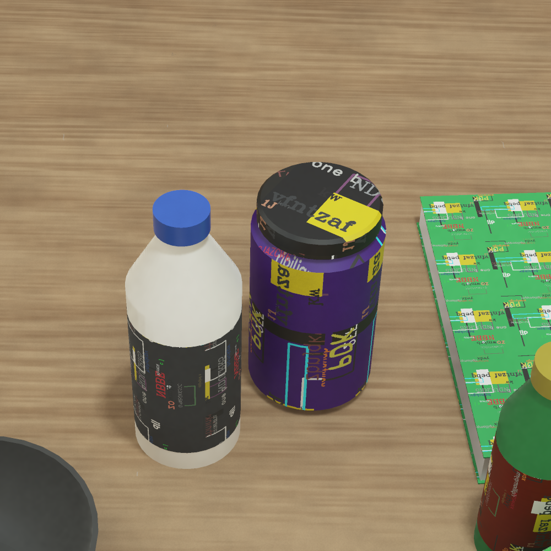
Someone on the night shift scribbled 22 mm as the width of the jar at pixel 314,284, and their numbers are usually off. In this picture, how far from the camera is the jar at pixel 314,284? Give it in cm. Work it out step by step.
True span ≈ 7.6 cm
Endpoints: (249, 284), (379, 288)
Span in pixels = sqrt((379 - 249)^2 + (288 - 284)^2) = 130 px
Focal length ≈ 1330 px
Depth = focal length * true span / span in pixels = 1330 * 7.6 / 130 = 77.8 cm
